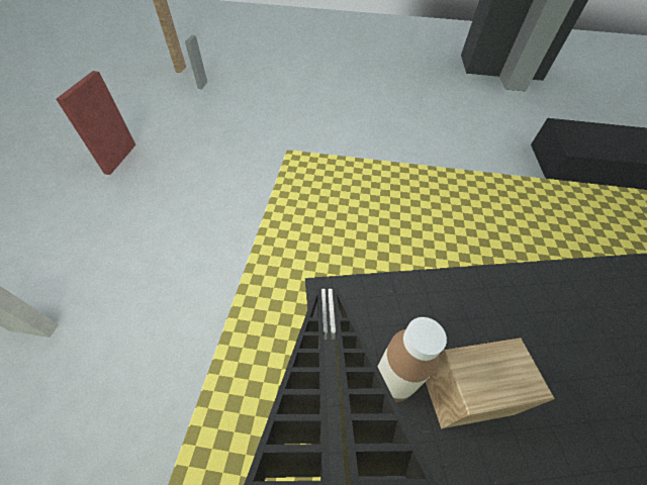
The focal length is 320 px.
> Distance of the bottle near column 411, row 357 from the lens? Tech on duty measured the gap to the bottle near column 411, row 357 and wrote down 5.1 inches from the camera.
5.1 inches.
